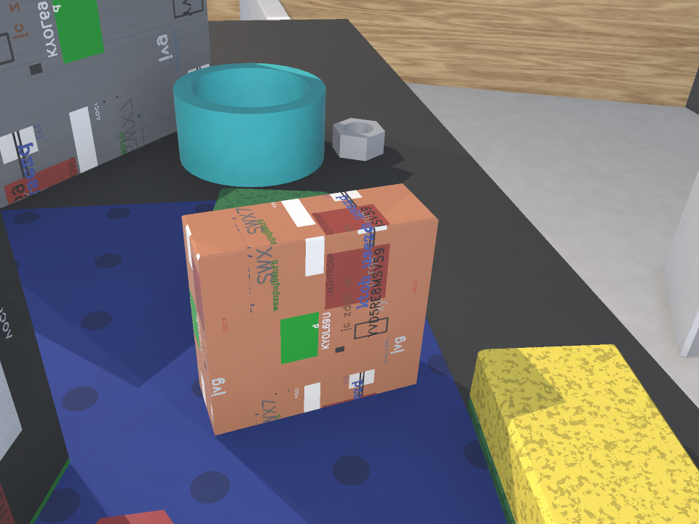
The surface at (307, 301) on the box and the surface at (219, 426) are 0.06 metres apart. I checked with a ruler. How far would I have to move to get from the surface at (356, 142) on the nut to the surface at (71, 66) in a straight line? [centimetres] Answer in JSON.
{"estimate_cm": 18}
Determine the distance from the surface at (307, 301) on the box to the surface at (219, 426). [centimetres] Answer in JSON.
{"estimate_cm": 6}
